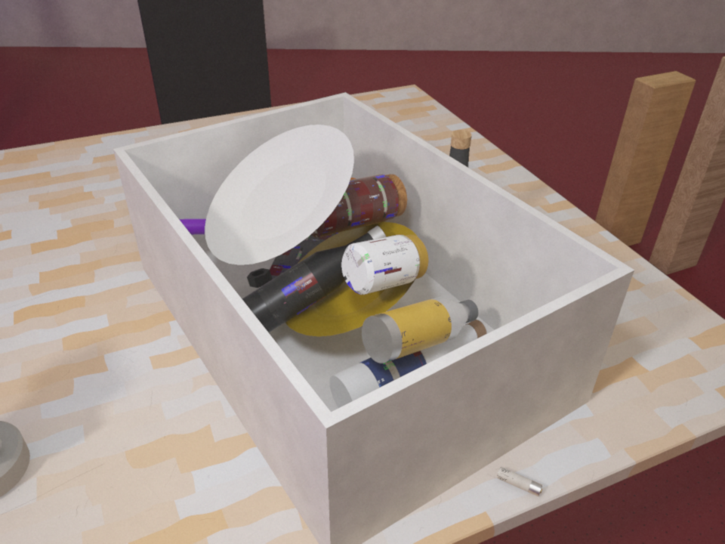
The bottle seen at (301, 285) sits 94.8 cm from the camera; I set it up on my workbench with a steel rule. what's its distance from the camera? 94.8 cm
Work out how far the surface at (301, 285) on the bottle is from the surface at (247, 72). Roughly 235 cm
